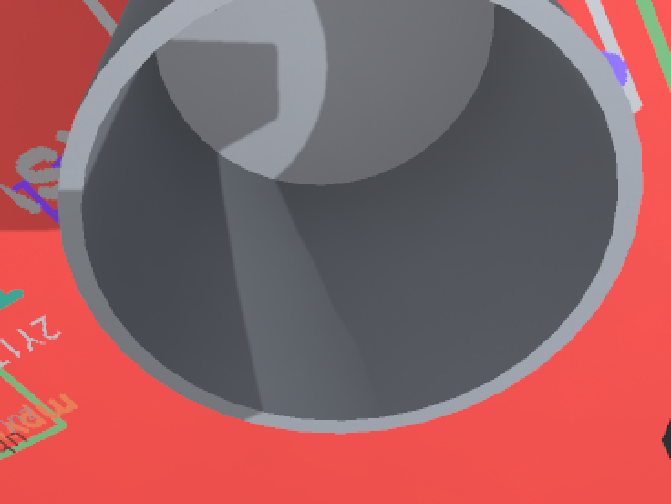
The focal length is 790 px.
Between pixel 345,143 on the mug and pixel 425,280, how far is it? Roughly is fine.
about 0.04 m

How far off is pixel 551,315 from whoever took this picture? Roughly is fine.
about 0.12 m

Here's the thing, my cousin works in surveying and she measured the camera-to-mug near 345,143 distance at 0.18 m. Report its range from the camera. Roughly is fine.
0.18 m

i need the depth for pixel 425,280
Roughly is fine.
about 0.15 m

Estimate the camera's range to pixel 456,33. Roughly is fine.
about 0.17 m

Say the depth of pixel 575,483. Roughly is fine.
about 0.26 m

